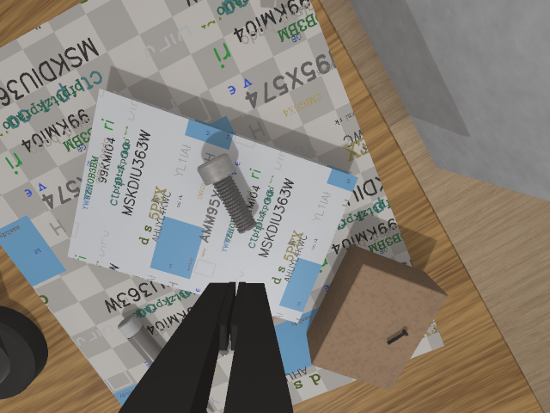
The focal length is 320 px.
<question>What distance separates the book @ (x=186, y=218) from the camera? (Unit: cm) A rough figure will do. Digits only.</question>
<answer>26</answer>
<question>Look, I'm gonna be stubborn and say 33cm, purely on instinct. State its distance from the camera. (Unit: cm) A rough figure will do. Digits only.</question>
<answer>26</answer>
